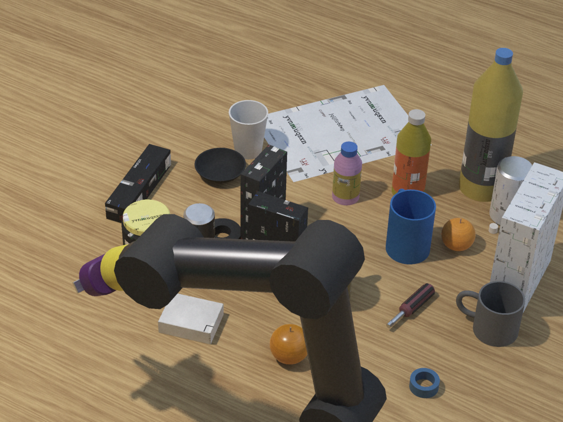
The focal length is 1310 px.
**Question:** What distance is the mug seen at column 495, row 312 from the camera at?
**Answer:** The mug seen at column 495, row 312 sits about 2.15 m away.

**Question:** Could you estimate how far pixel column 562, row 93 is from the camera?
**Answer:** 2.72 m, roughly.

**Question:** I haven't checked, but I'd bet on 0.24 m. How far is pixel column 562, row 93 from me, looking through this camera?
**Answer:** Estimated at 2.72 m.

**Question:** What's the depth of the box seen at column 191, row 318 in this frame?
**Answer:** I'd say 2.19 m.

